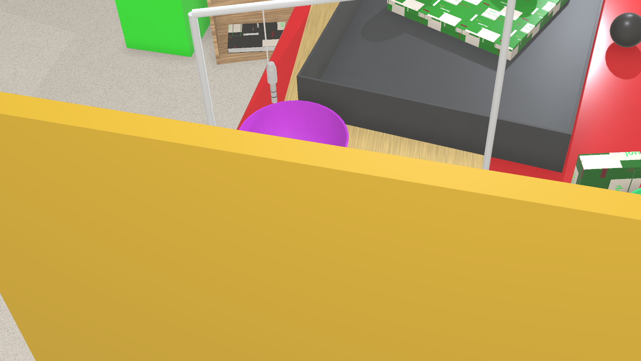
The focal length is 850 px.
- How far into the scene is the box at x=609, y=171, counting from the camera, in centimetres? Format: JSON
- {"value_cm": 111.9}
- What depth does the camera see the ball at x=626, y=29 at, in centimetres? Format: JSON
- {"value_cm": 136.1}
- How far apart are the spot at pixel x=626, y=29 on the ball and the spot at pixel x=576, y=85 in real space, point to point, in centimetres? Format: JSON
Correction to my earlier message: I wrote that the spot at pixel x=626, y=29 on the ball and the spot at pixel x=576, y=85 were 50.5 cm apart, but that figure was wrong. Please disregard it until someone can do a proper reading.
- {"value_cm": 13}
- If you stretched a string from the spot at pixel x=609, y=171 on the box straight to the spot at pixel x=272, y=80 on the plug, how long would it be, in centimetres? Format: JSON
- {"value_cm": 48.6}
